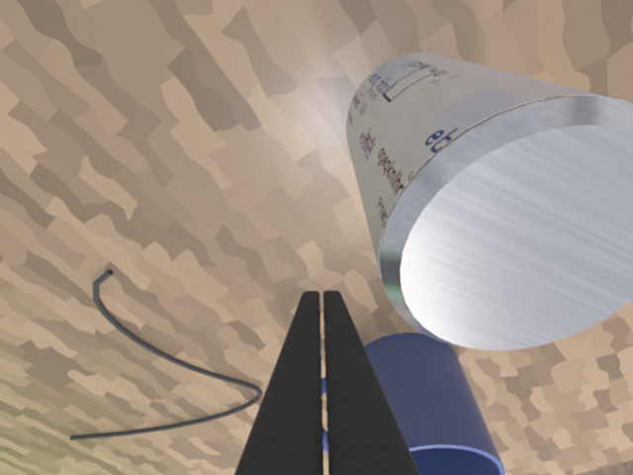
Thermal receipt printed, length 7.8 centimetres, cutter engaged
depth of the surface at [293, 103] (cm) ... 17.4
